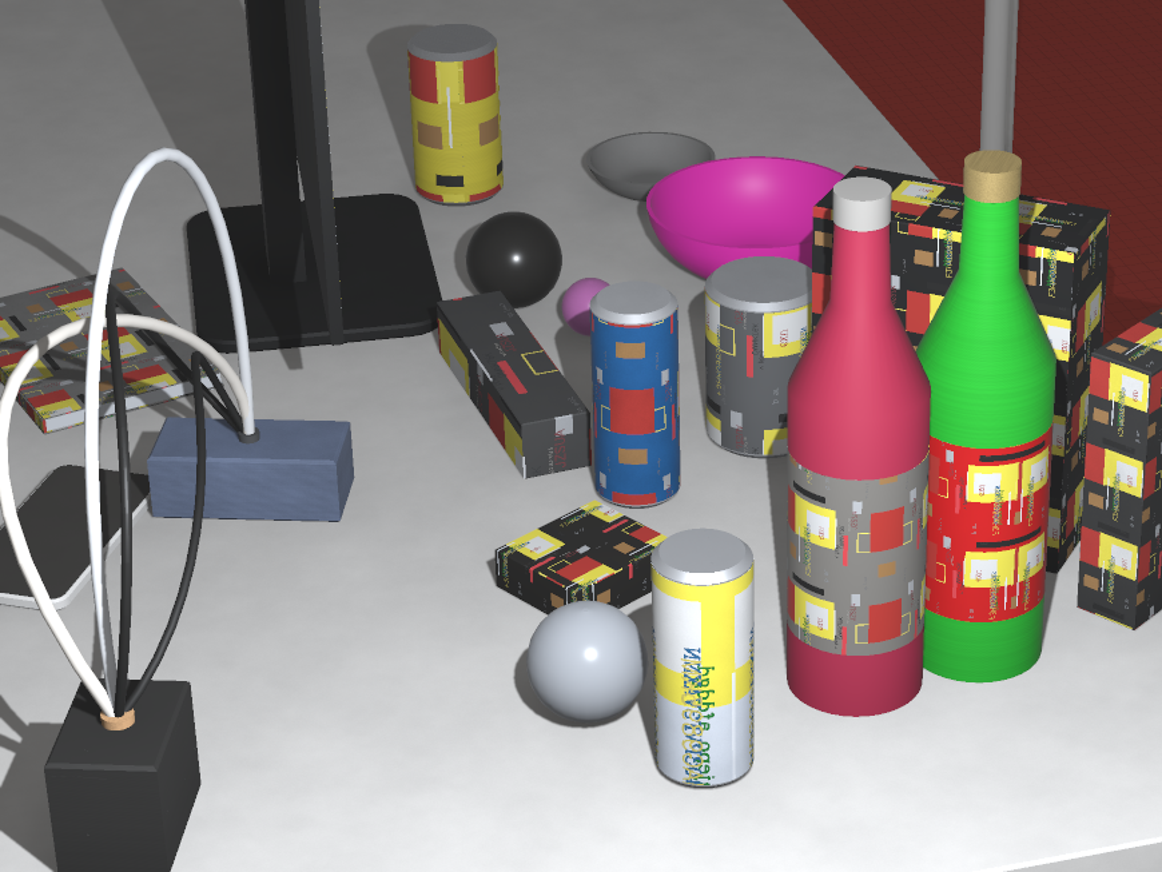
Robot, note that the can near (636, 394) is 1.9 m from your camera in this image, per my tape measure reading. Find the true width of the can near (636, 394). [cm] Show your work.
Depth = 190.0 cm (as stated)
Edge pixels: (592, 395), (679, 394)
Span in the image = √((679 - 592)² + (395 - 394)²) = 87 px
Focal length ≈ 3090 px
True span = depth · span in the image / focal length = 190.0 · 87 / 3090 = 5.3 cm
